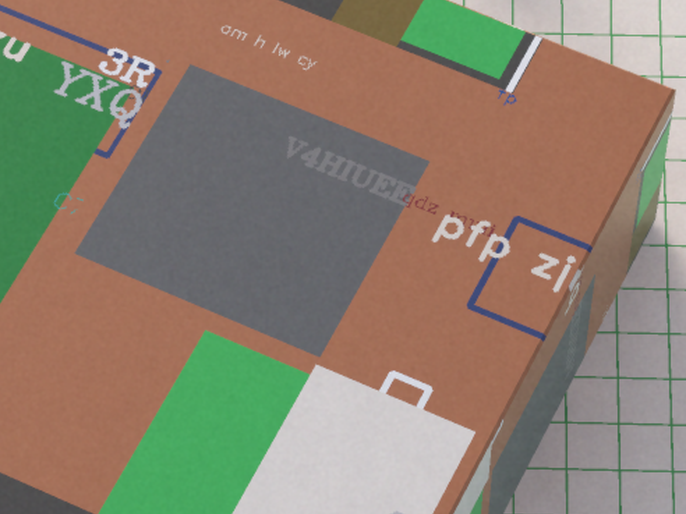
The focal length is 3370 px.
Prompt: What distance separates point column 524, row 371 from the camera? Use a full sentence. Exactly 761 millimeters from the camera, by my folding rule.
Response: In camera coordinates, point column 524, row 371 has a depth of 761 millimeters.

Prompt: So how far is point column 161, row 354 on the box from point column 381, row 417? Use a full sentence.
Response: As the crow flies, point column 161, row 354 on the box to point column 381, row 417 is 52 millimeters.

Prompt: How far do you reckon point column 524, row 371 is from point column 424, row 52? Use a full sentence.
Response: The direct distance between point column 524, row 371 and point column 424, row 52 works out to 90 millimeters.

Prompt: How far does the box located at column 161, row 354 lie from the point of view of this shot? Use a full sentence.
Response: The depth of the box located at column 161, row 354 is 763 millimeters.

